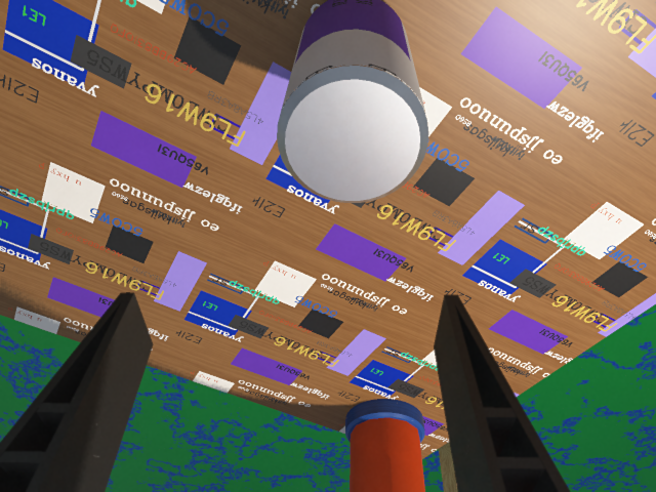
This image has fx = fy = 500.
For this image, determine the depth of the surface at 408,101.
approx. 20 centimetres
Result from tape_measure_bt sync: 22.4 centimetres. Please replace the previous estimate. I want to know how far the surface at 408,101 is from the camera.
22.4 centimetres
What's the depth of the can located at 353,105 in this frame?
approx. 22.5 centimetres
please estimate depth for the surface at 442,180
approx. 40.8 centimetres
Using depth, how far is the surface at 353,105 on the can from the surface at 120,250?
approx. 33.2 centimetres
